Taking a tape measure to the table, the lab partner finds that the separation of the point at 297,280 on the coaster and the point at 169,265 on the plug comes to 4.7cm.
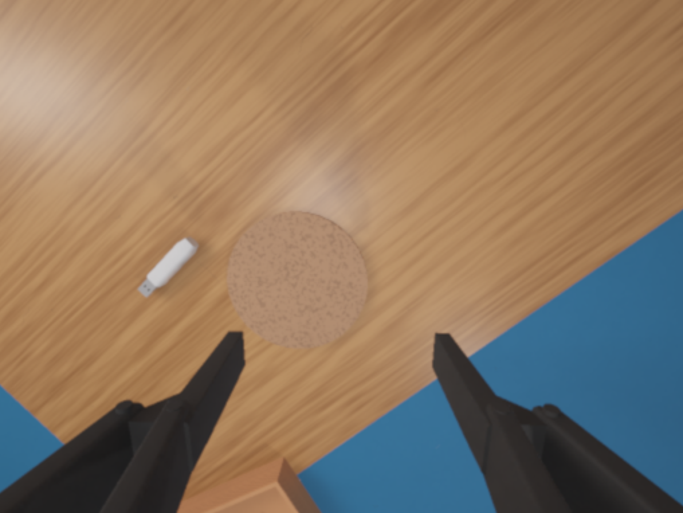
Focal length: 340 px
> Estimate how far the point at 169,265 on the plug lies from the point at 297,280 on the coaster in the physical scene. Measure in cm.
4.7 centimeters
